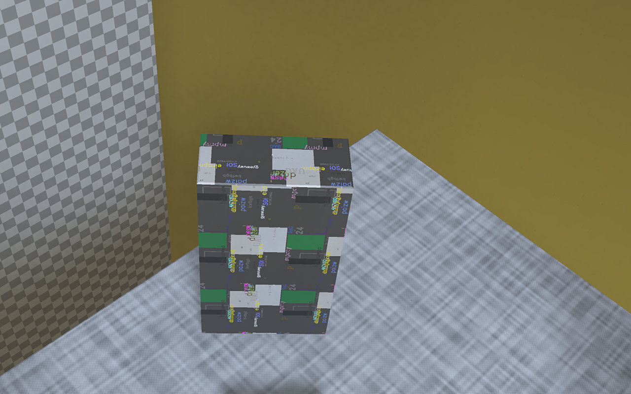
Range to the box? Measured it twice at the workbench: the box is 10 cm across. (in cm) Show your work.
True size ≈ 10.0 cm (given)
Edge pixels: (198, 233), (344, 234)
Size in pixels = √((344 - 198)² + (234 - 233)²) = 146 px
Focal length ≈ 770 px
Distance = focal length · true size / size in pixels = 770 · 10.0 / 146 = 52.7 cm
